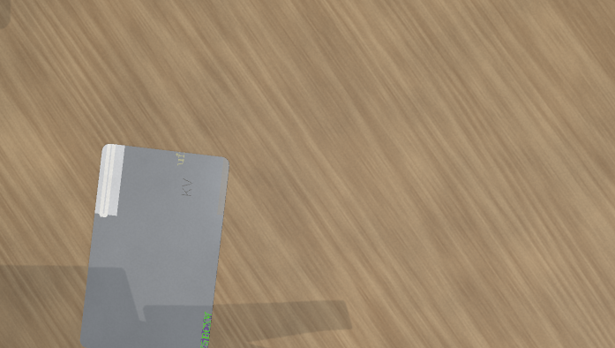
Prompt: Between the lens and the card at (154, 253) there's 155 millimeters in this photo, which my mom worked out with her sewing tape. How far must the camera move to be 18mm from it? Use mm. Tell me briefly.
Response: That comes to 137mm.

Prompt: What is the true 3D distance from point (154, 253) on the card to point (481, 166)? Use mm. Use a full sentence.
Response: In the real scene, point (154, 253) on the card and point (481, 166) are separated by 124mm, point to point.

